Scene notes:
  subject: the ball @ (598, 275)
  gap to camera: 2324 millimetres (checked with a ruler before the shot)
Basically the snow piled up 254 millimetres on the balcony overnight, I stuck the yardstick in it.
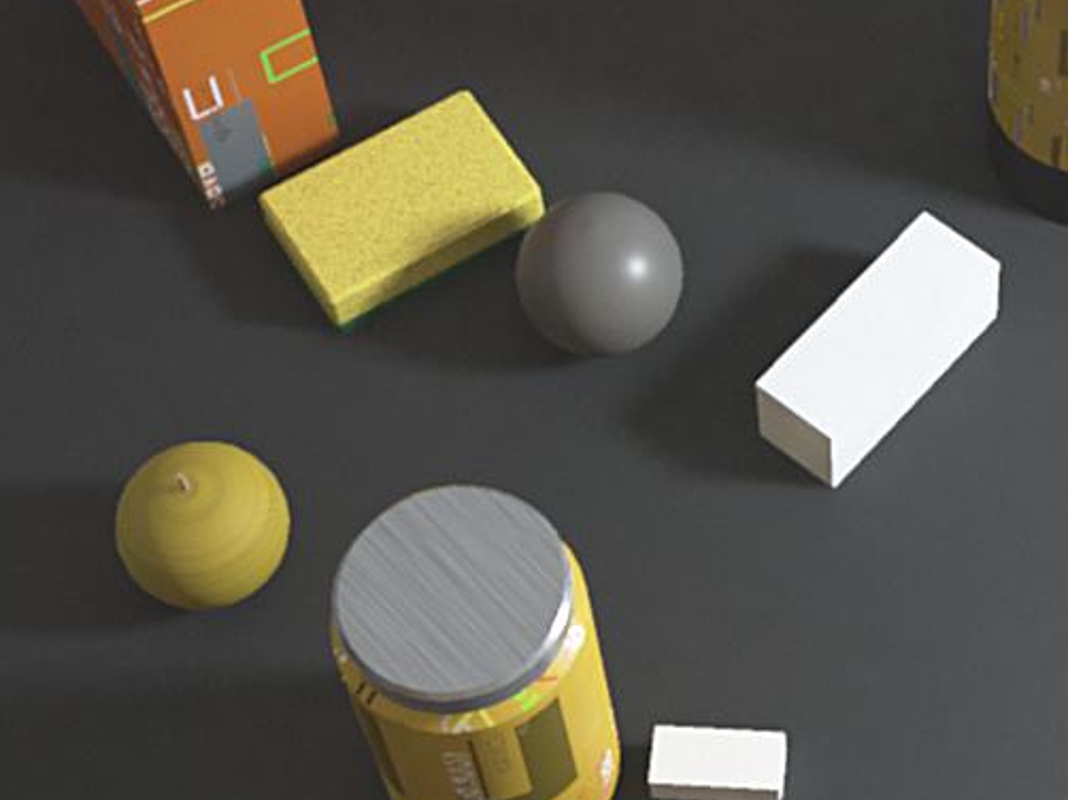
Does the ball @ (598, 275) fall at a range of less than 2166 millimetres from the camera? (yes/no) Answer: no
